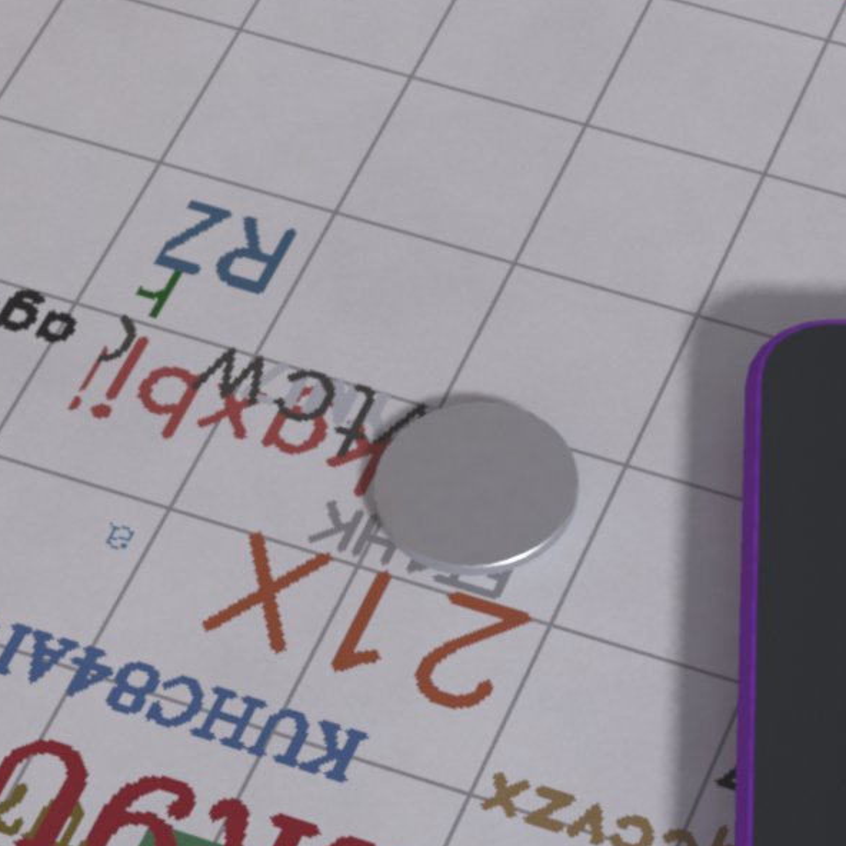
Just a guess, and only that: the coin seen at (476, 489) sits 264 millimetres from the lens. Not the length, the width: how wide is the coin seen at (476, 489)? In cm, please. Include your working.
Depth ≈ 45.6 cm
Endpoints: (375, 488), (578, 488)
Size in pixels = 578 − 375 = 203 px
Focal length ≈ 3810 px
Real size = depth × size in pixels ÷ focal length = 45.6 × 203 ÷ 3810 = 2.4 cm
